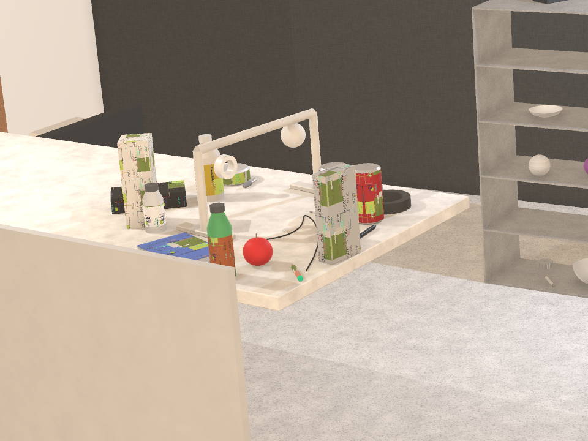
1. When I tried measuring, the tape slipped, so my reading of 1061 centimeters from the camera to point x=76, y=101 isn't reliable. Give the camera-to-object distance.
706 centimeters
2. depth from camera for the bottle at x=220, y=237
332 centimeters
